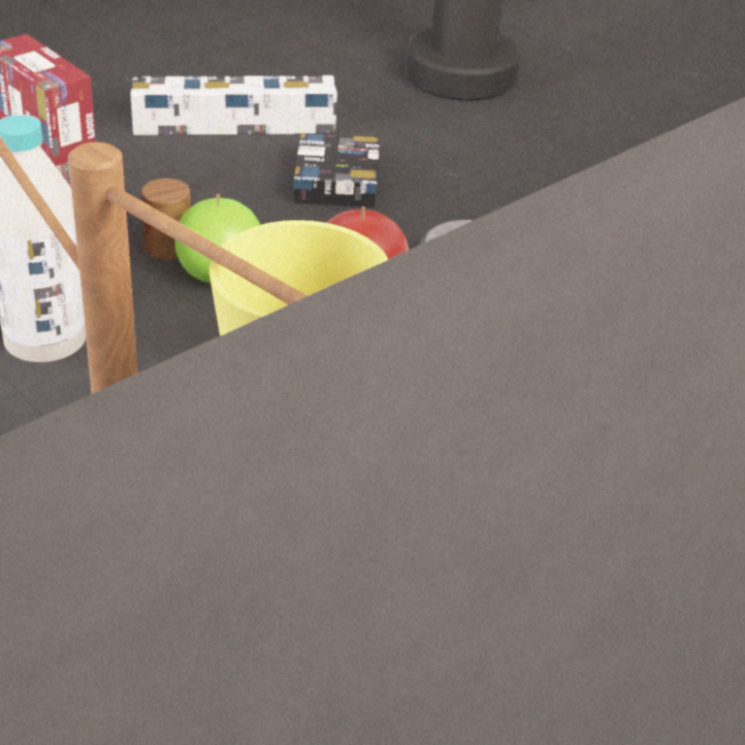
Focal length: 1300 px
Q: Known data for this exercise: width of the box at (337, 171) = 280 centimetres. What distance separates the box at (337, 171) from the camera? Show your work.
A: 280 centimetres can't be right, so I'll go by the picture.
Physical size ≈ 7.4 cm
Opposite edges: (295, 168), (377, 172)
Size in pixels = √((377 − 295)² + (172 − 168)²) = 82 px
Distance from the camera = focal length × physical size / size in pixels = 1300 × 7.4 / 82 = 117.3 cm
